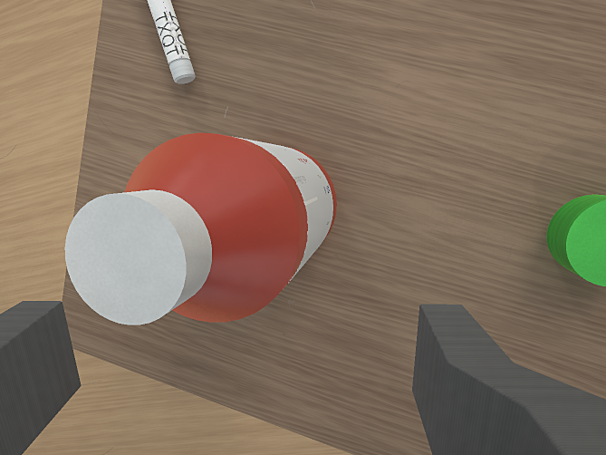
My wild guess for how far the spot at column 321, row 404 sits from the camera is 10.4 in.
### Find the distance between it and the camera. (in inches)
9.1

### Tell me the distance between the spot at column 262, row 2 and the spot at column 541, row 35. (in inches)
5.3

